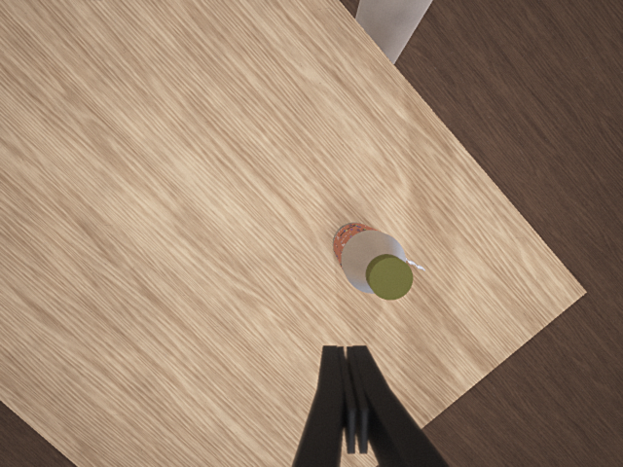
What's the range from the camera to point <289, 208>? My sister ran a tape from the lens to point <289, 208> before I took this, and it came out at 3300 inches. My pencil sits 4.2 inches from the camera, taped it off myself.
3300 inches can't be right. It looks like about 13.5 inches.
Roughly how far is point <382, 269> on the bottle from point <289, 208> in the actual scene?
7.2 inches.
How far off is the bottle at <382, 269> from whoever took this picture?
7.4 inches.
